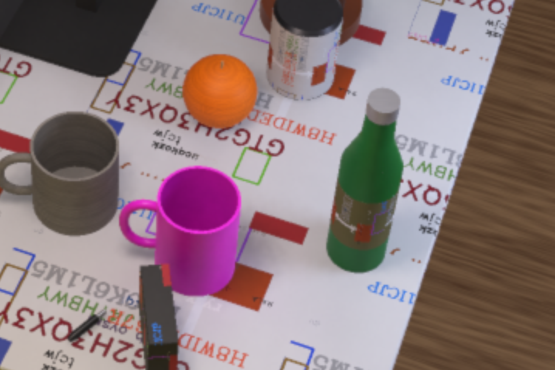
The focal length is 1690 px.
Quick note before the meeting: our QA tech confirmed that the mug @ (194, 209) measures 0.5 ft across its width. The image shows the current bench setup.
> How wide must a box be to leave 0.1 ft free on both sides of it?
0.7 ft
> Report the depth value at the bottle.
7.1 ft
